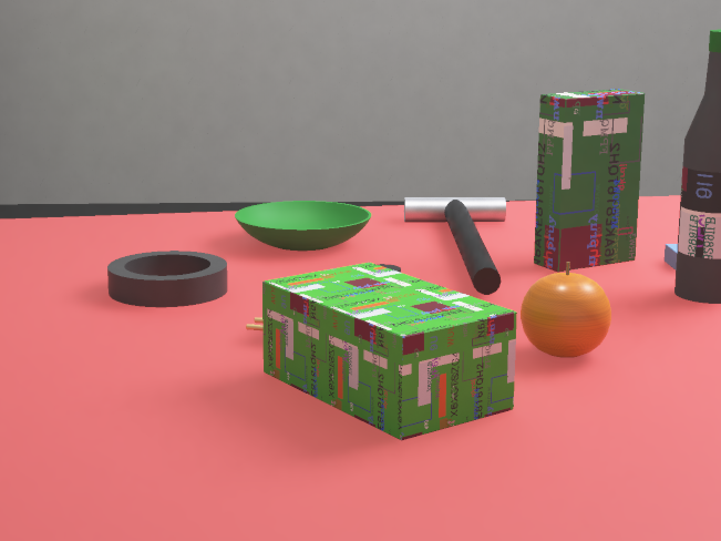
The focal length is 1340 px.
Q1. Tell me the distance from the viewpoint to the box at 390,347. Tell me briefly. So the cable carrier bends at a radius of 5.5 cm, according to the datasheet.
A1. The box at 390,347 sits 84.3 cm from the camera.

